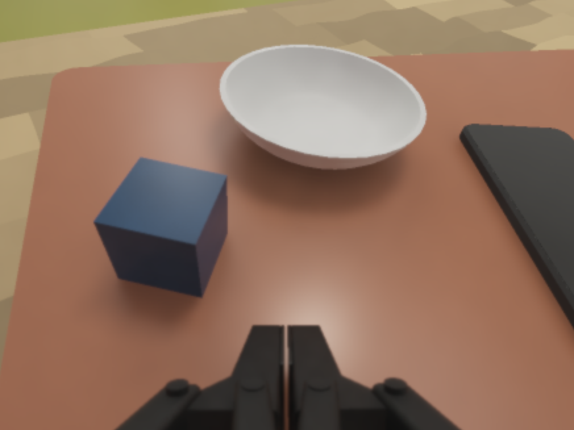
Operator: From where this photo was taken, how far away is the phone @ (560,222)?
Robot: About 0.181 m.
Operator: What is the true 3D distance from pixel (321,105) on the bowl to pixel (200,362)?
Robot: My estimate is 0.17 m.
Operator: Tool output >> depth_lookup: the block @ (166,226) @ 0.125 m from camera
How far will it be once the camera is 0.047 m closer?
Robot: Going by the figure you gave, it's 0.078 m.
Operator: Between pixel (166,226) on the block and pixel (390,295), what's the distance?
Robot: It comes to 0.096 m.
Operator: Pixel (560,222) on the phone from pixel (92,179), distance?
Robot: It comes to 0.235 m.
